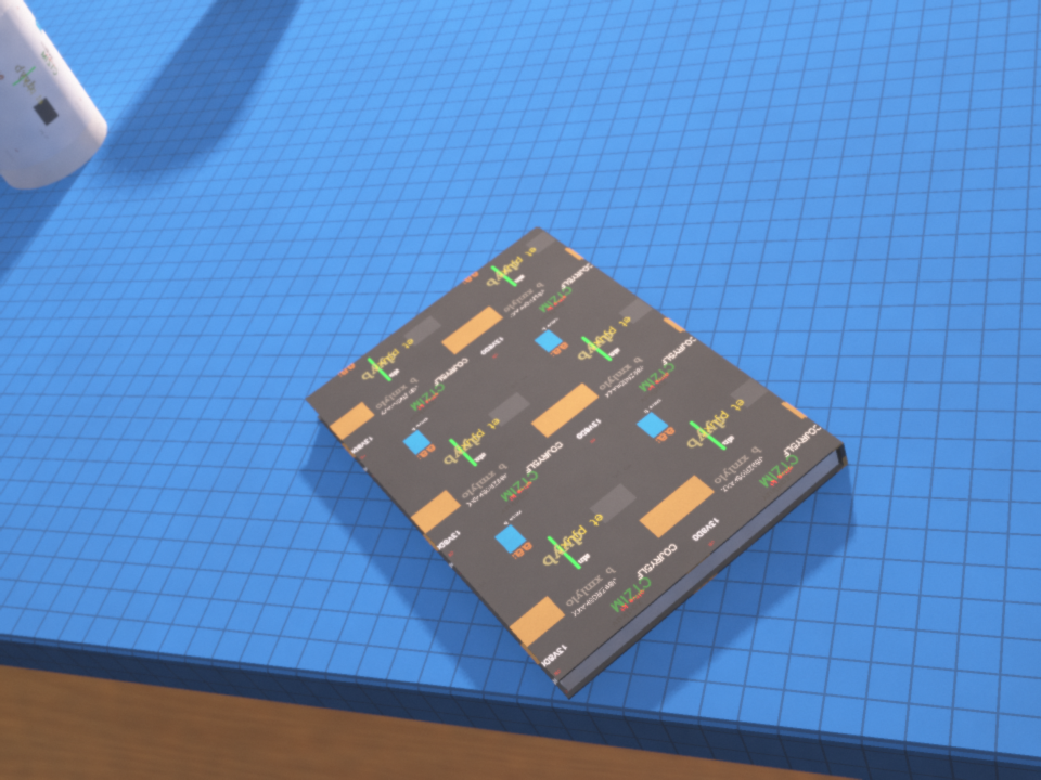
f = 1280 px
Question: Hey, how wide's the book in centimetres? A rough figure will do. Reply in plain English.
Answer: Around 13cm, I'd say.

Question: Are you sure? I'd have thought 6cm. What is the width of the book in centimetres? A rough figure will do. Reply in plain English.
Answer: I'd estimate 13cm.

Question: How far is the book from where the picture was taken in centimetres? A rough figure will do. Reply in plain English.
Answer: About 47cm.

